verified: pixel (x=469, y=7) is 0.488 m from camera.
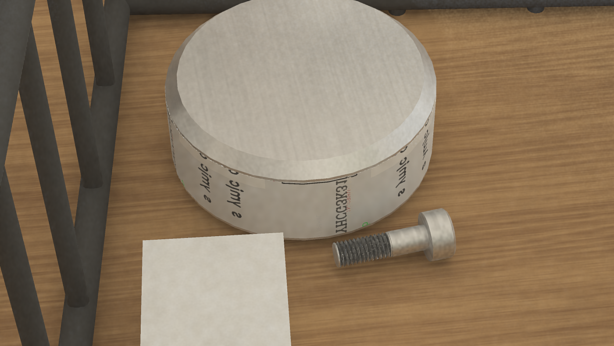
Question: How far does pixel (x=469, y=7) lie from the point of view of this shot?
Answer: 0.488 m

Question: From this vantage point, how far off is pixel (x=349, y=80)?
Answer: 0.418 m

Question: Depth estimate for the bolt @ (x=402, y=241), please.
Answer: 0.405 m

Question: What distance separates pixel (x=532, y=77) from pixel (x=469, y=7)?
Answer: 0.038 m

